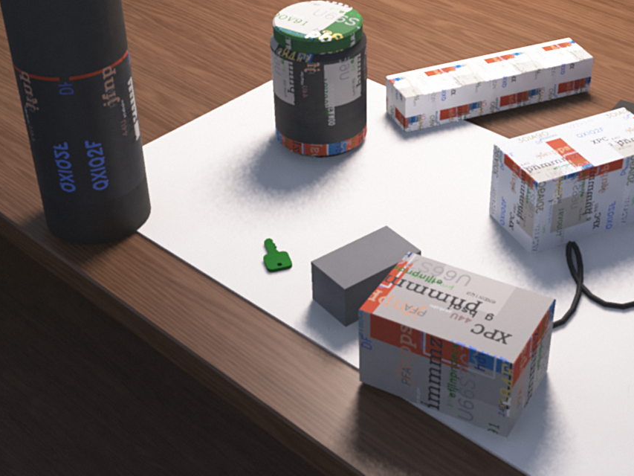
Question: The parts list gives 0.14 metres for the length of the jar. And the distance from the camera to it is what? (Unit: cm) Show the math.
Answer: Physical size ≈ 14.0 cm (your figure)
Edge pixels: (318, 1), (318, 157)
Apparent size = 157 − 1 = 156 px
Focal length ≈ 1120 px
Depth = focal length × physical size ÷ apparent size = 1120 × 14.0 ÷ 156 = 100.5 cm
